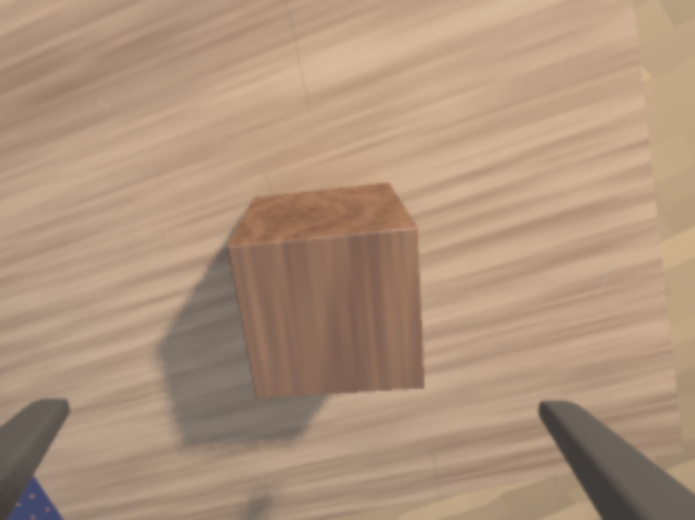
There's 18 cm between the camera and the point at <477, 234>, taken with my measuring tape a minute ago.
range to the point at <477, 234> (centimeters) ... 18
